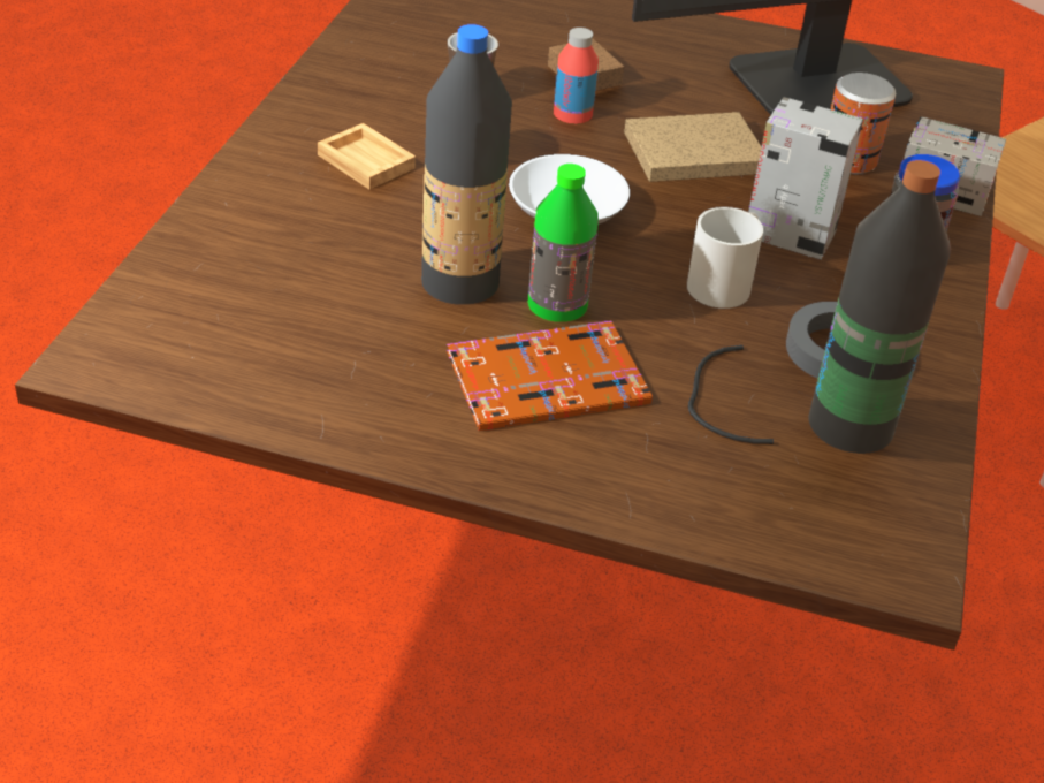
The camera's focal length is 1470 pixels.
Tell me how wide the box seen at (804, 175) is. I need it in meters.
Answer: ~0.1 meters
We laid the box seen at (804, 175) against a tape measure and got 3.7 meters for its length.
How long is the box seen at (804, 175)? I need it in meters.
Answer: Roughly 0.17 meters. The 3.7 meters figure must have the wrong number or unit.
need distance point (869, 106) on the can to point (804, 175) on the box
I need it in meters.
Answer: ~0.2 meters
